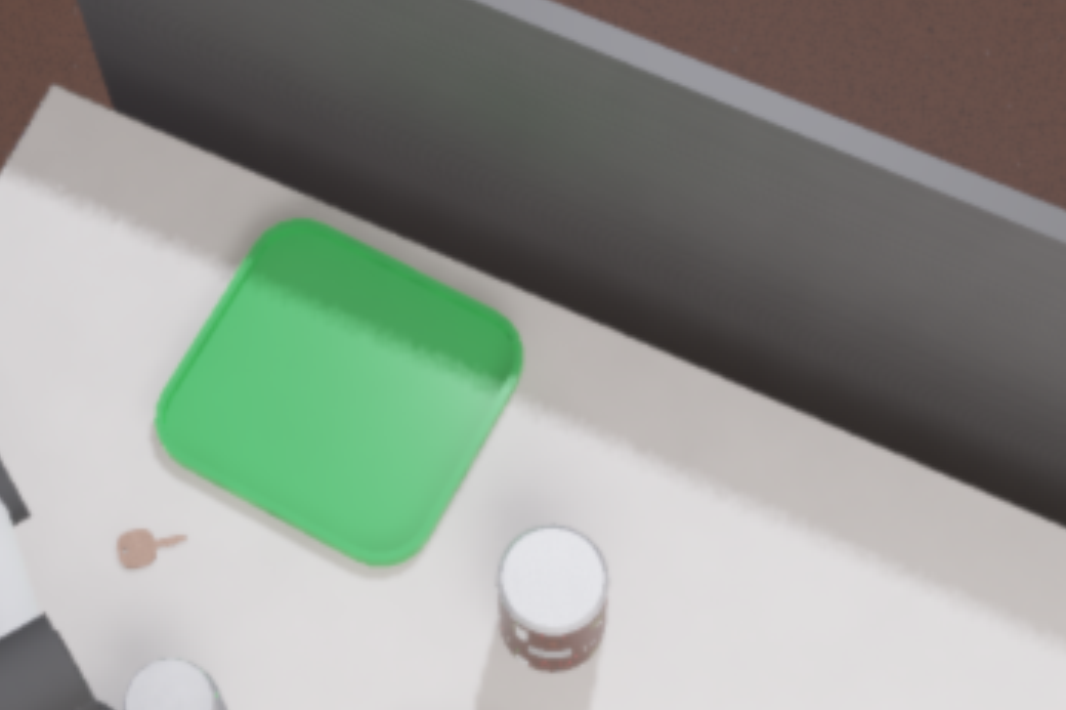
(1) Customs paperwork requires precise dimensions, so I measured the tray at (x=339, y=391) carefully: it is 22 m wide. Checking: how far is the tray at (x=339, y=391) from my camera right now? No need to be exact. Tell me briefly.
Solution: 197 cm.
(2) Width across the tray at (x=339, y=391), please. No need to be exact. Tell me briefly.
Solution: 22 m can't be right. It looks like about 22 cm.
